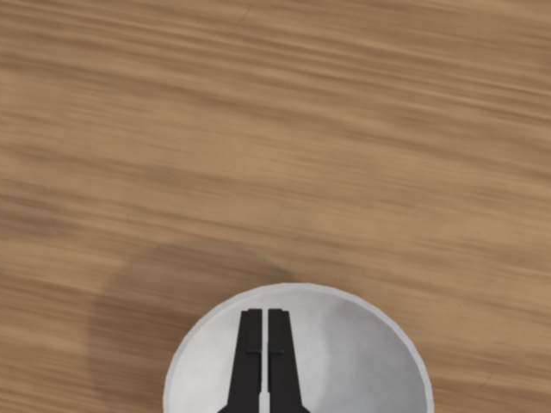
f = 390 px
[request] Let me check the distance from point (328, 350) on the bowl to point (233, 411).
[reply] 11.3 cm.
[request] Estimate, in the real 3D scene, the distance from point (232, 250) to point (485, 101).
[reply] 14.7 cm.
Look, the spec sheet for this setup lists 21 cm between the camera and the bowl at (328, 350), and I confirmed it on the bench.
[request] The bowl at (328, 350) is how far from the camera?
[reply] 21 cm.
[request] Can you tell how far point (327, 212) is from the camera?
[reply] 20.5 cm.
